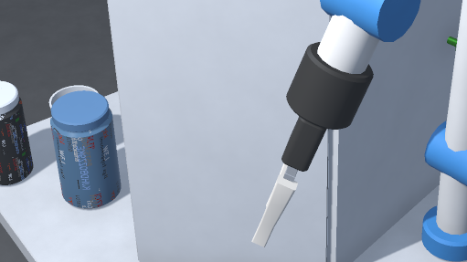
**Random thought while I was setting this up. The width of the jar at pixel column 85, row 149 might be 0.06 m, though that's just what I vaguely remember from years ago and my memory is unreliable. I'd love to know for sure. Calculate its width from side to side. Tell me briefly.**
The jar at pixel column 85, row 149: about 0.08 m.

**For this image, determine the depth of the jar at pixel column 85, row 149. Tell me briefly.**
About 1.53 m.

